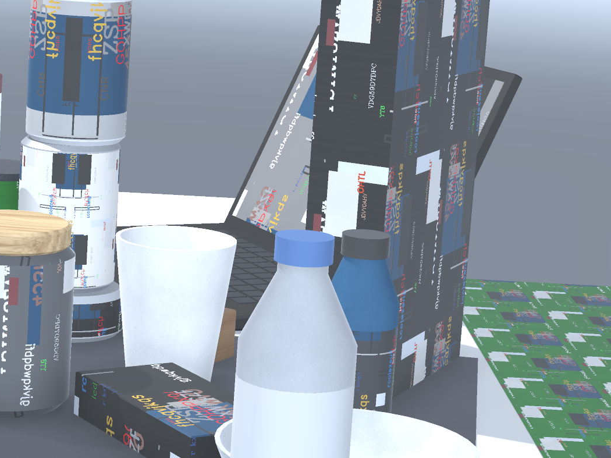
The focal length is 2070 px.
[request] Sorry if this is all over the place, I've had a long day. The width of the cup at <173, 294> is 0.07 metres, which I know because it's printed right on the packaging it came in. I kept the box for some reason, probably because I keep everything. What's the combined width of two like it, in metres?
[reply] 0.14 metres.
